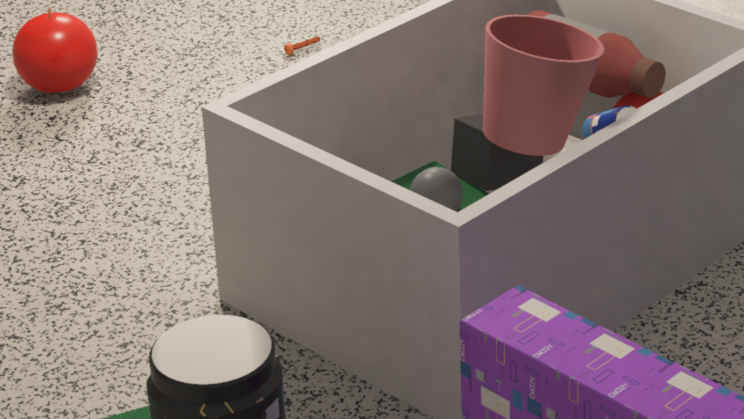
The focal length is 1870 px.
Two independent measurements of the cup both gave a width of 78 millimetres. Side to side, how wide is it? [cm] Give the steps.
True size ≈ 7.8 cm, as given
No estimate is needed, so the answer is 7.8 cm.
